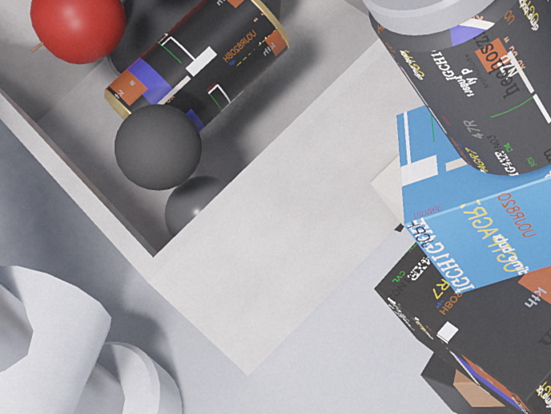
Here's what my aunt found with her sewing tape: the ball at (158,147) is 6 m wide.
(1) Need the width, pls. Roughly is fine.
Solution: About 6 cm, going by the photo. Is 6 m a typo?
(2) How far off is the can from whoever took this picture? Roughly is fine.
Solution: 96 cm.
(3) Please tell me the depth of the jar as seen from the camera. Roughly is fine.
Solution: 56 cm.
